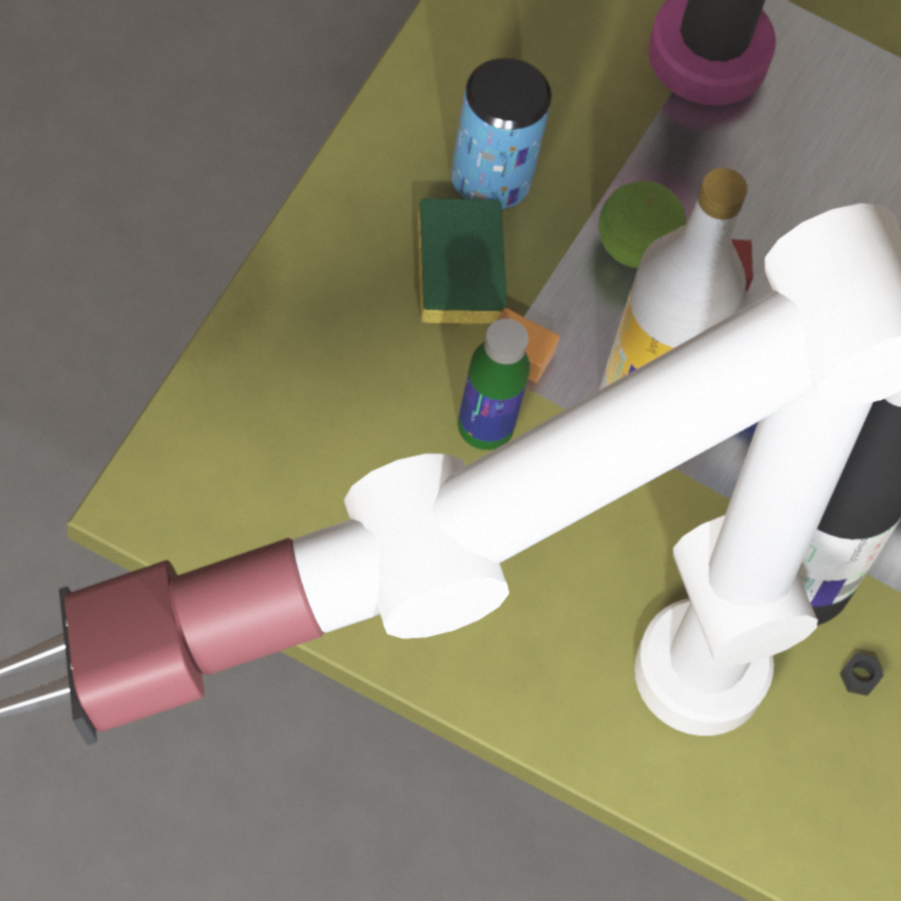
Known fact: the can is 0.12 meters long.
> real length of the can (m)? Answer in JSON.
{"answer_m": 0.12}
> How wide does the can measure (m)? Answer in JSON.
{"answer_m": 0.07}
